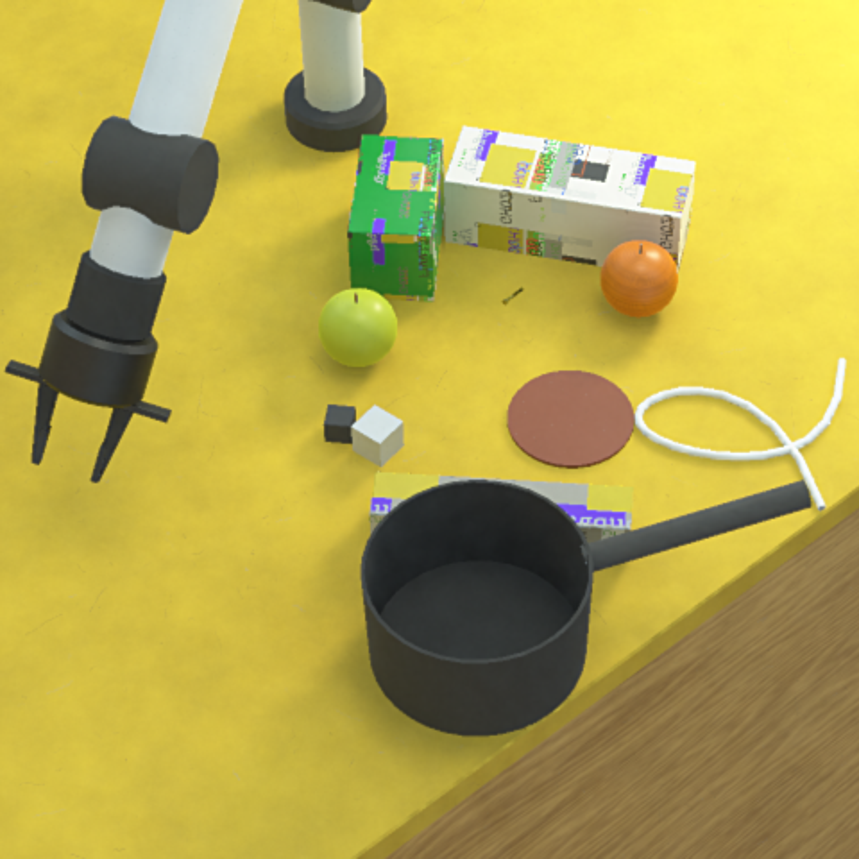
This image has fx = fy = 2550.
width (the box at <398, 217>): 0.08 meters
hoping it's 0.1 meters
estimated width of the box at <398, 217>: 0.08 meters
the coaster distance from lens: 2.07 meters
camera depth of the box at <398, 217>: 2.12 meters
